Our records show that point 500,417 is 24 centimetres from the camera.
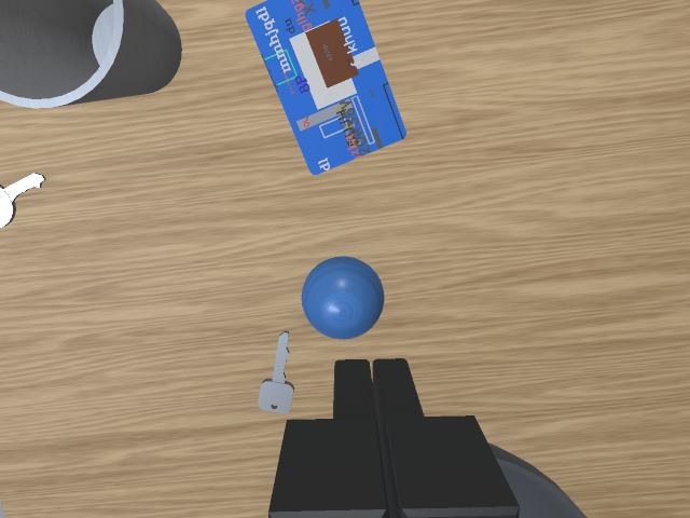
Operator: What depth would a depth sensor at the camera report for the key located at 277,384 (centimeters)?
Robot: 23.4 centimetres
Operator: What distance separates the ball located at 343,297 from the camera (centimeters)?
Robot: 19 centimetres
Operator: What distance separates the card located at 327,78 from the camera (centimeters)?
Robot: 20.1 centimetres
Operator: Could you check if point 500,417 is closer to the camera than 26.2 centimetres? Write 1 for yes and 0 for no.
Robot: 1
